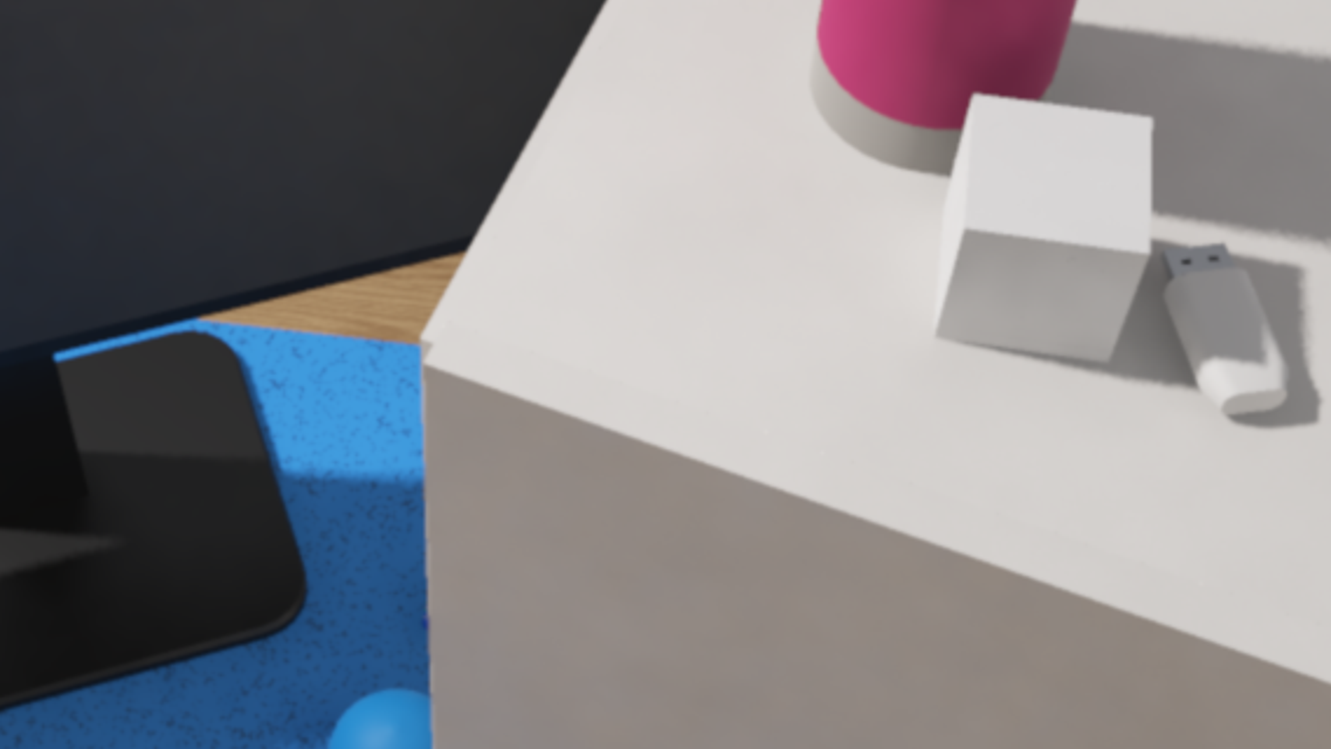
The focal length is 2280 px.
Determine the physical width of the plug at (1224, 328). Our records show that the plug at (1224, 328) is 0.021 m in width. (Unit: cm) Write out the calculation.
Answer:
Real size ≈ 2.1 cm (your figure)
Answer: 2.1 cm
